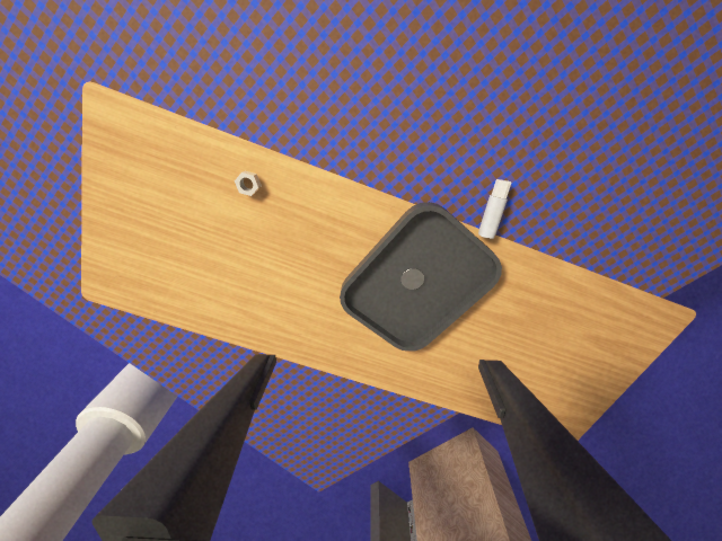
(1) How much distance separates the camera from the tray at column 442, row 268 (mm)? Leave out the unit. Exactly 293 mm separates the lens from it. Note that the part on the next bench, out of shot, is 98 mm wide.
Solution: 293
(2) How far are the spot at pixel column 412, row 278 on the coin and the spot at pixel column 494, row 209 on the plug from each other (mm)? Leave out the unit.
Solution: 89
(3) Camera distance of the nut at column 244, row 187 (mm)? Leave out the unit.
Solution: 266
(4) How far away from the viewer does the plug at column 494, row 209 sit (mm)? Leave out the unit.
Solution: 260
